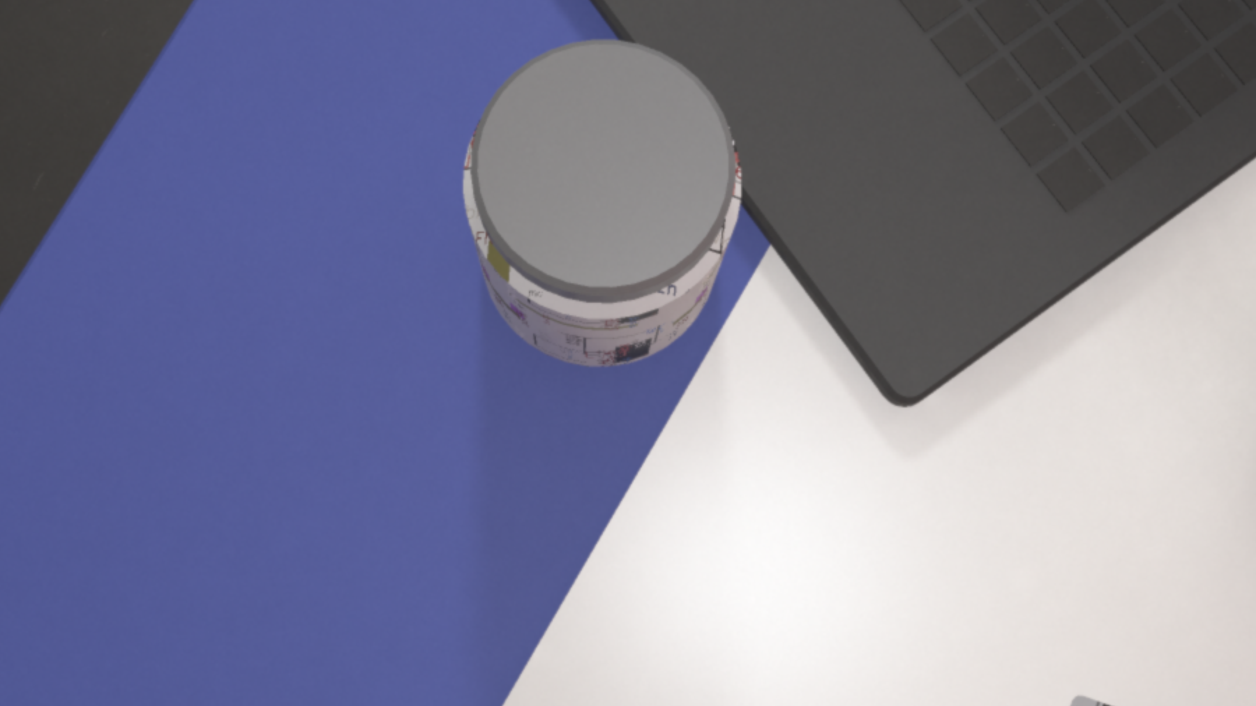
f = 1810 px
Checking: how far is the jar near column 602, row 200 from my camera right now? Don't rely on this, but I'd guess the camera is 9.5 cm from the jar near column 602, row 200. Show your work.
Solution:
Actual size ≈ 7.6 cm
Opposite edges: (467, 153), (725, 248)
Size in the image = √((725 − 467)² + (248 − 153)²) = 275 px
Distance = focal length × actual size ÷ size in the image = 1810 × 7.6 ÷ 275 = 50.0 cm
